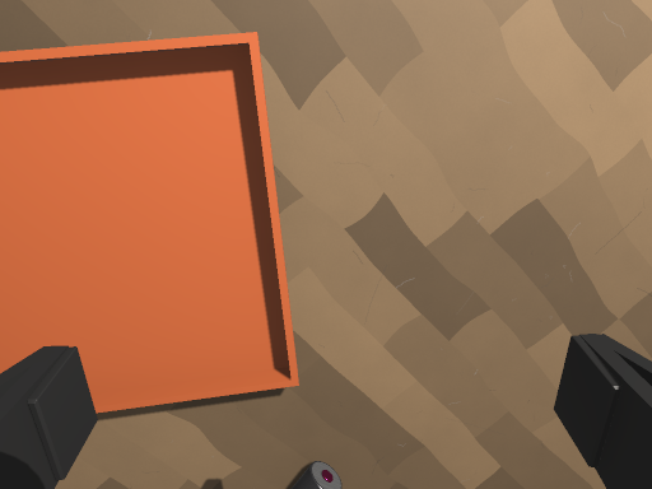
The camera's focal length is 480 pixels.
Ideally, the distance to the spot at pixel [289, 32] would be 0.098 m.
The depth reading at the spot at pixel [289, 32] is 0.19 m.
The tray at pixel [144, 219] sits 0.206 m from the camera.
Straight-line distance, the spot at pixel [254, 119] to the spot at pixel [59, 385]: 0.139 m.
